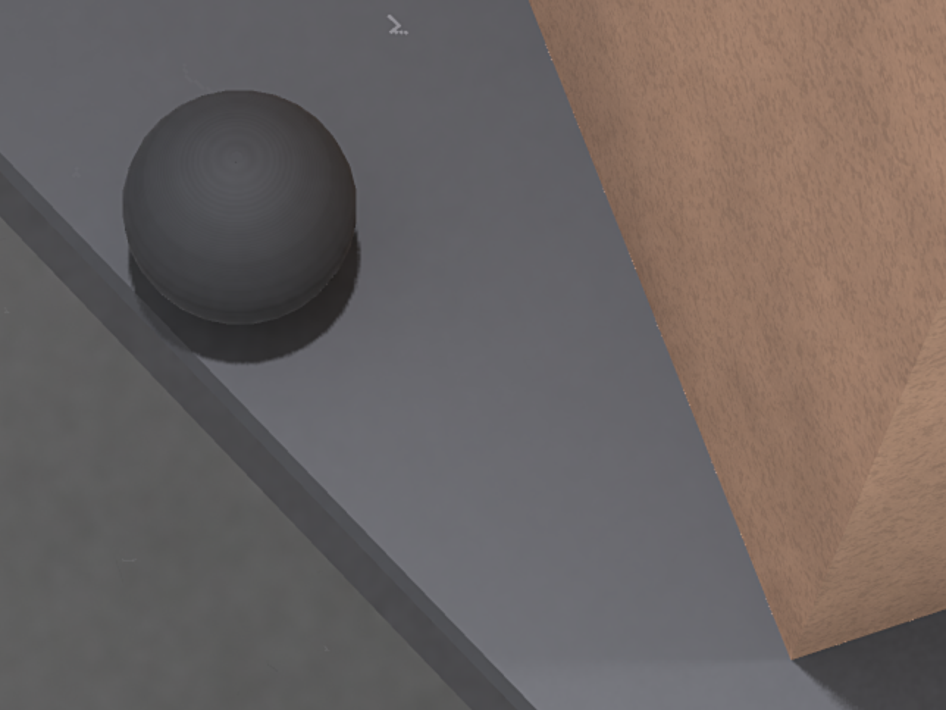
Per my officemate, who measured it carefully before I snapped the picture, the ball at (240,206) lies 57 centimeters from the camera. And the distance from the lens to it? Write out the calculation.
Depth = 57.0 cm, as given
So the depth is 57.0 cm.
